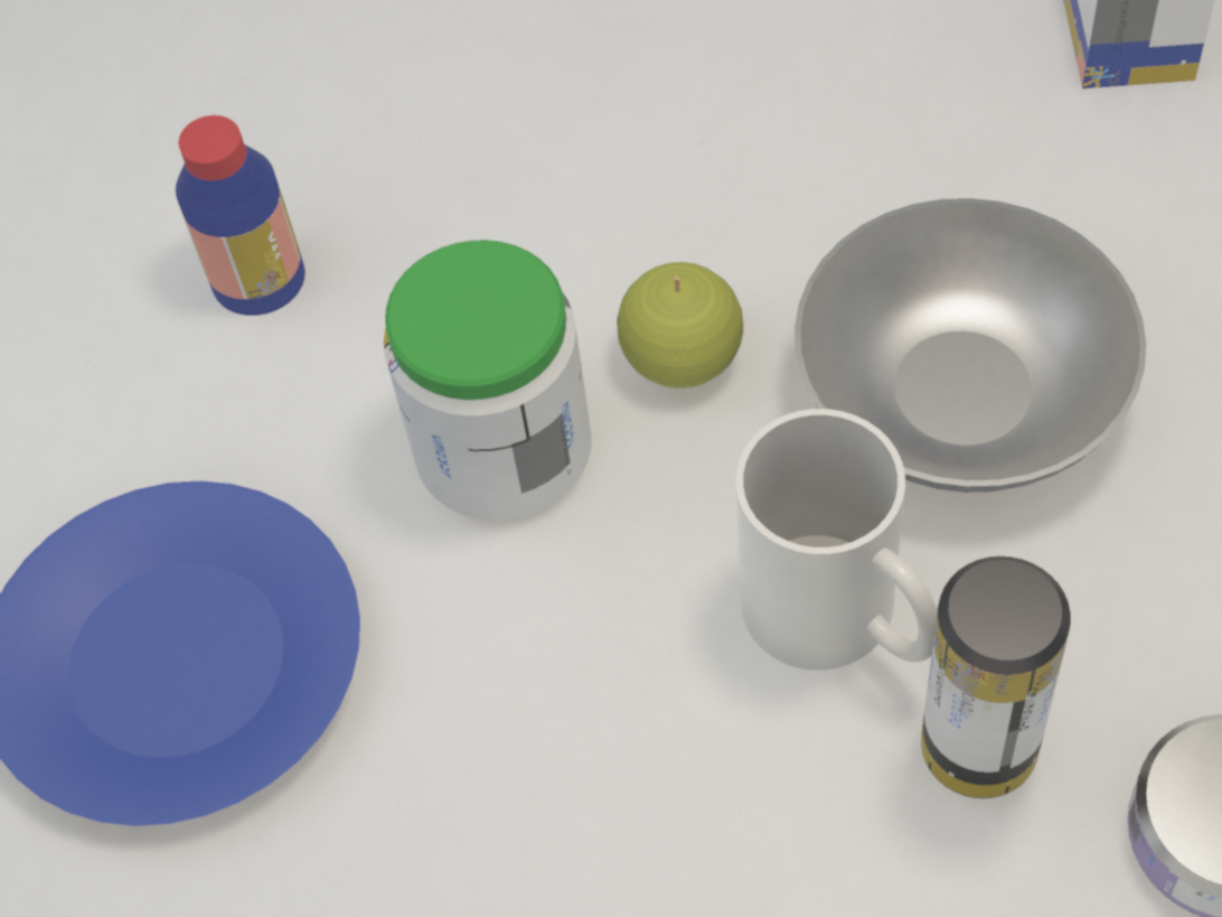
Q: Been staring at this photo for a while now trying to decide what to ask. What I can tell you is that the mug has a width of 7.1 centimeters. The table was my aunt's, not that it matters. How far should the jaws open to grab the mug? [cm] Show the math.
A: Real span ≈ 7.1 cm (from the question)
No estimate is needed, so the answer is 7.1 cm.
